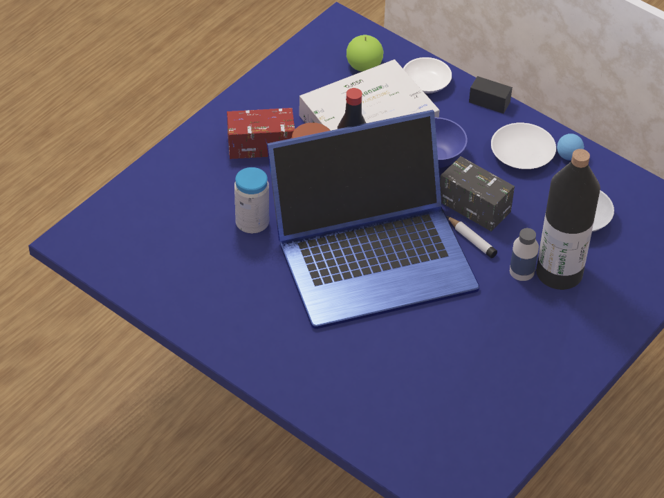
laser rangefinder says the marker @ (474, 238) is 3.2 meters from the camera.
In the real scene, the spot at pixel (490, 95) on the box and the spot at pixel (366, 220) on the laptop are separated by 0.4 meters, point to point.
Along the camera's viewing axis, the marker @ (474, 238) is 3.2 meters out.
